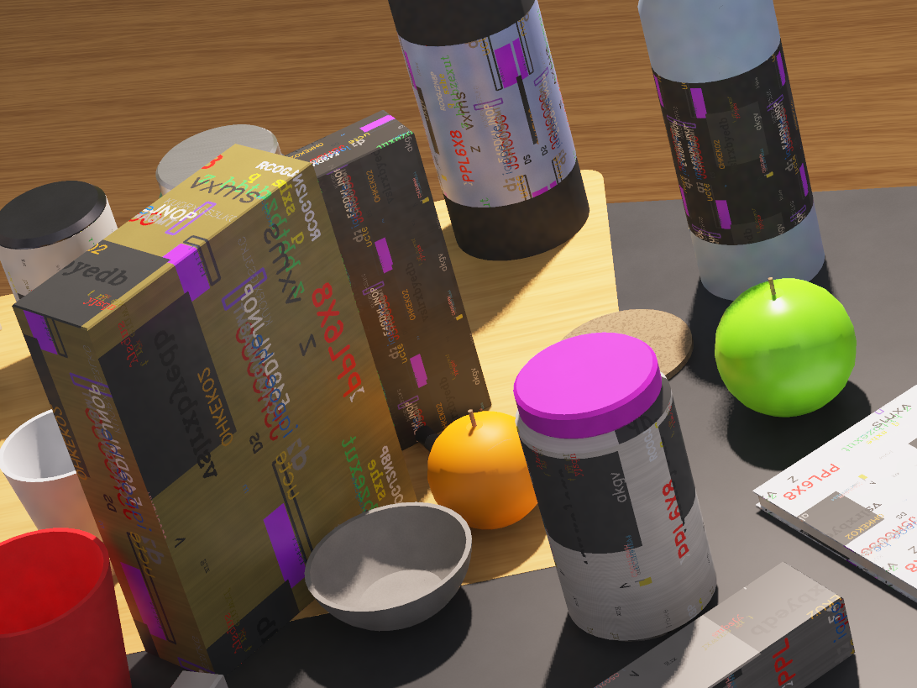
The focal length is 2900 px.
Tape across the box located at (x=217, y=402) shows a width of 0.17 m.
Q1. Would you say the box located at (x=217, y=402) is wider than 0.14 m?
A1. Yes.

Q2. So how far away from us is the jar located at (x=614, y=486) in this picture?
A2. The range from the camera to the jar located at (x=614, y=486) is 1.4 m.

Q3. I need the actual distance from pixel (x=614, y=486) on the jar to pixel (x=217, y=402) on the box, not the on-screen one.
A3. As the crow flies, pixel (x=614, y=486) on the jar to pixel (x=217, y=402) on the box is 0.21 m.

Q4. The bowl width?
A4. The physical width of the bowl comes out to 0.09 m.

